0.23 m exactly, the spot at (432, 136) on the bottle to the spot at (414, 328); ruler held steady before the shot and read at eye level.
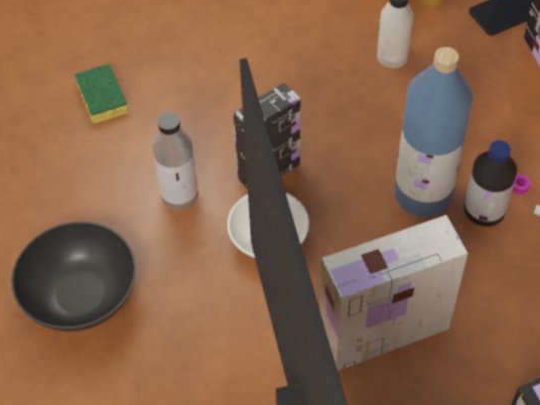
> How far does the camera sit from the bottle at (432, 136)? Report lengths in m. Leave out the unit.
1.28
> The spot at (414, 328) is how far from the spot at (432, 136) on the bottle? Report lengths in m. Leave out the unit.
0.23
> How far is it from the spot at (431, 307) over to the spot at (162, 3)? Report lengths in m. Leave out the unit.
0.67
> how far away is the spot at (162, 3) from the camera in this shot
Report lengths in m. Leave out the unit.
1.64
